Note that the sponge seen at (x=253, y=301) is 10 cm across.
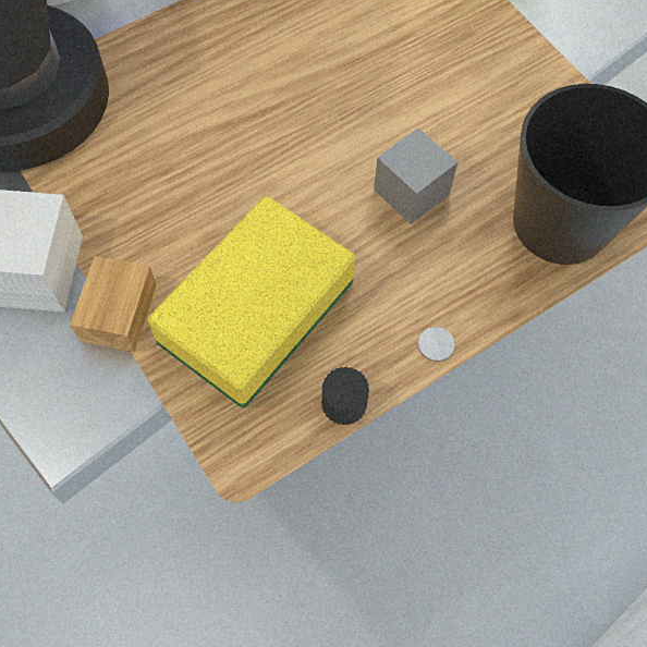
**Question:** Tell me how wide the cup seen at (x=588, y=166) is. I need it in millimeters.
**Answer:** approximately 139 mm

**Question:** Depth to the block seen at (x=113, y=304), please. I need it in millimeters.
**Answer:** approximately 668 mm

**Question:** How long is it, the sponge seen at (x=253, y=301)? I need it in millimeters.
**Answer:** approximately 148 mm

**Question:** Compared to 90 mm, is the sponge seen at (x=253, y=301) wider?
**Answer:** yes

